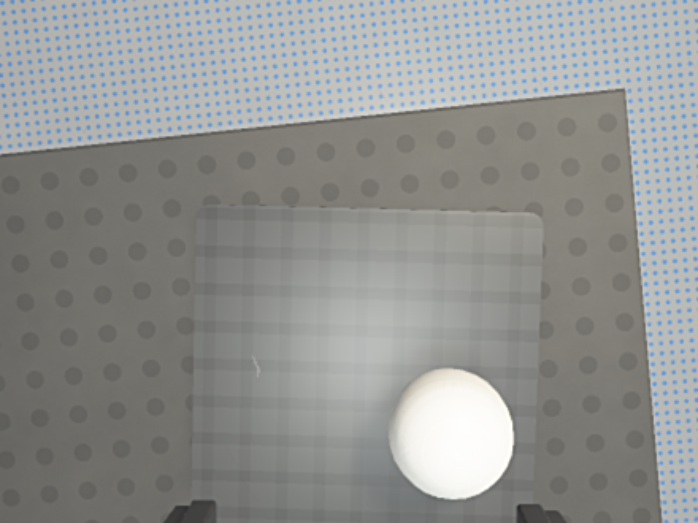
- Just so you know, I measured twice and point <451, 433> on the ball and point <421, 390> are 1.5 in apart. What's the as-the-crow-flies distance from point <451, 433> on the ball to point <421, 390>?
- It's 1.5 in, as stated.
